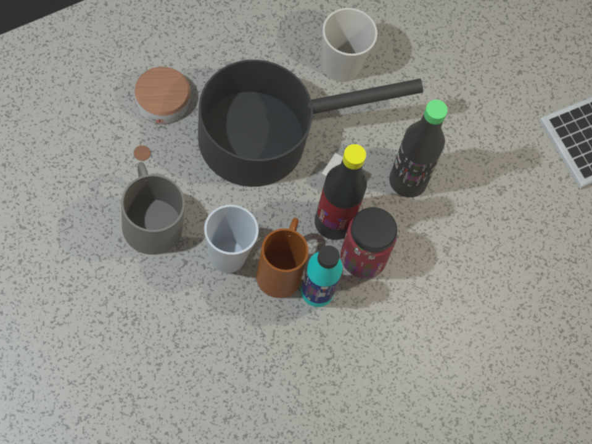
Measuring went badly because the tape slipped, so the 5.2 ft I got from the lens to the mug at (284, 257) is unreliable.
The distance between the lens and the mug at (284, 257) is 7 ft.
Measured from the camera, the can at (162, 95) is 7.2 ft away.
